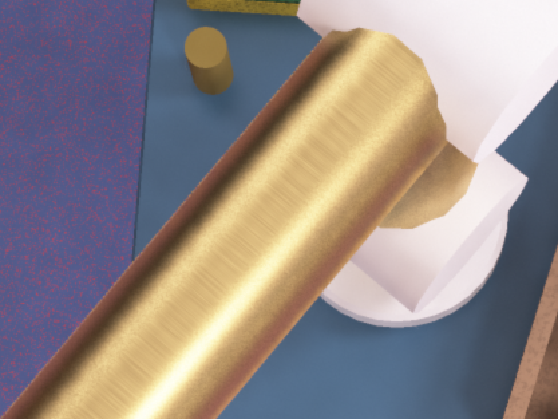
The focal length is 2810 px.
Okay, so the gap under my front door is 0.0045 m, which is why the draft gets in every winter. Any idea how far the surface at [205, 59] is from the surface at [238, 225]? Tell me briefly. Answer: Close to 0.41 m.
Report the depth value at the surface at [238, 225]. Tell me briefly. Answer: About 1.4 m.
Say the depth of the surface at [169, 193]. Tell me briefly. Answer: That's 1.86 m.
